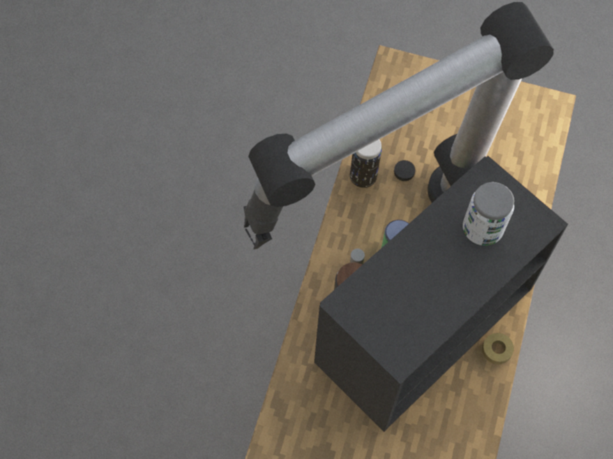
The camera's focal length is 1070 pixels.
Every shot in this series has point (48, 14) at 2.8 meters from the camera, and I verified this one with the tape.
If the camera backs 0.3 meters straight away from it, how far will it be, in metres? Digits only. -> 3.1
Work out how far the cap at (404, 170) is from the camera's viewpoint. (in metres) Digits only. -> 2.01
